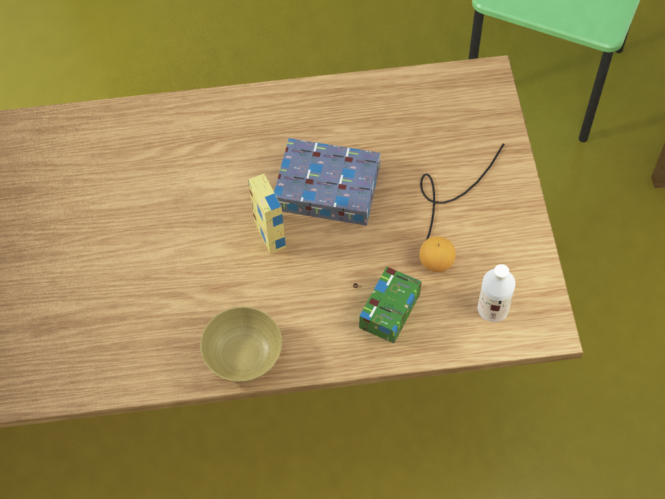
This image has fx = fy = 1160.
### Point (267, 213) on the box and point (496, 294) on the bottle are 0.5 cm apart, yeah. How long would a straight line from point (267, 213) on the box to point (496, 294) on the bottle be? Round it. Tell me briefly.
That 0.5 cm doesn't fit this picture. I'd estimate 0.5 m.

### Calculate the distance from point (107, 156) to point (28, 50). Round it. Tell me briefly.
Looks like 1.2 m.

